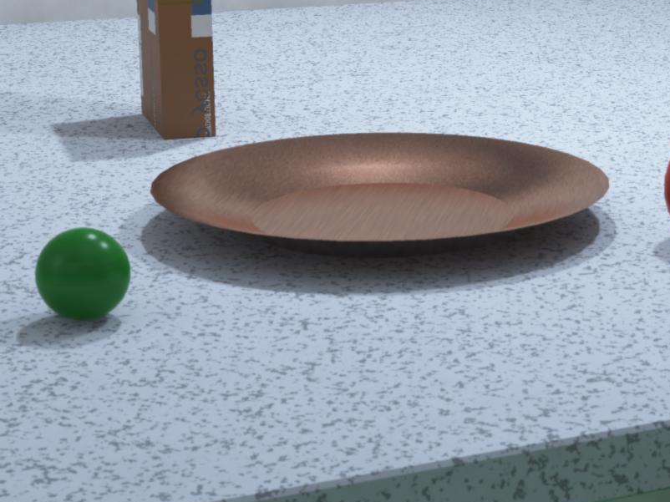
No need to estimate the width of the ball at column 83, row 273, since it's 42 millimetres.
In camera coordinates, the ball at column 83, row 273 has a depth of 856 millimetres.
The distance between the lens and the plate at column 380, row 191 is 1110 millimetres.
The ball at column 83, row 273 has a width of 42 millimetres.
